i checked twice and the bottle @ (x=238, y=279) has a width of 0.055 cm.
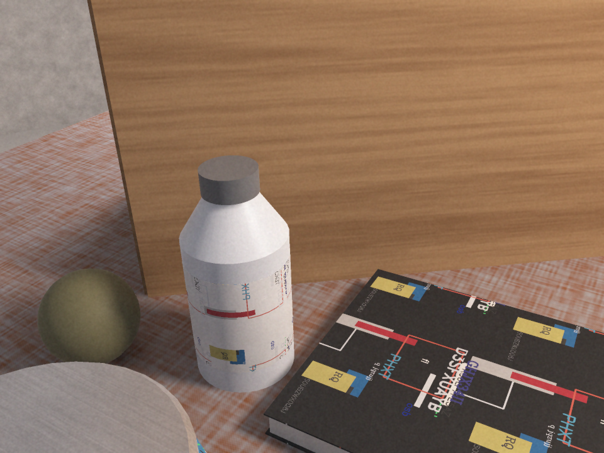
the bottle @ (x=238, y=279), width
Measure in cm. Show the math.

0.055 cm can't be right, so I'll go by the picture.
Distance ≈ 31.2 cm
Endpoints: (184, 276), (290, 271)
Apparent span = sqrt((290 - 184)^2 + (276 - 271)^2) = 106 px
Focal length ≈ 600 px
Physical span = distance * apparent span / focal length = 31.2 * 106 / 600 = 5.5 cm
